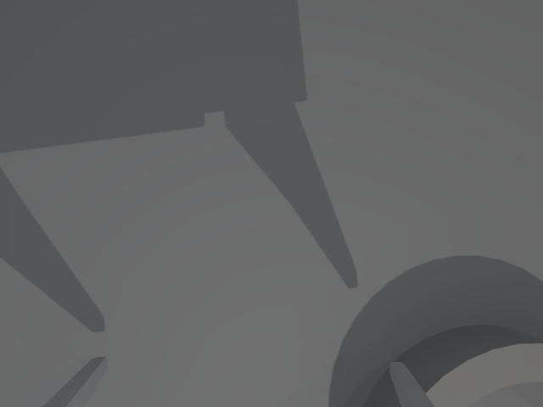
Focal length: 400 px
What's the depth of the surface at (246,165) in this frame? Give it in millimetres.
138 millimetres
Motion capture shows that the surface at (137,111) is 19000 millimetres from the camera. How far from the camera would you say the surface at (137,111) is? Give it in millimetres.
I think there's been a mix-up: it looks like 135 millimetres, not 19000 millimetres.
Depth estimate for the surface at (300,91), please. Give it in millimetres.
142 millimetres
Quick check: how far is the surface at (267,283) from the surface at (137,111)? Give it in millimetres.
72 millimetres
